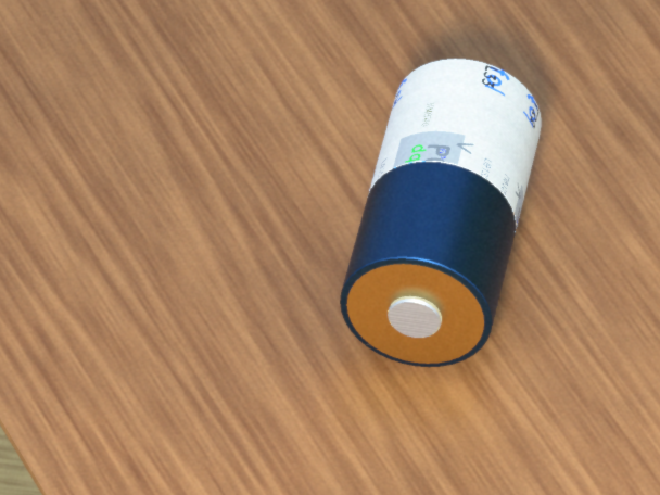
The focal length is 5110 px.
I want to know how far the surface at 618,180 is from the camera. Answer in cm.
89.7 centimetres
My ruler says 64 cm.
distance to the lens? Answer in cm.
64 centimetres
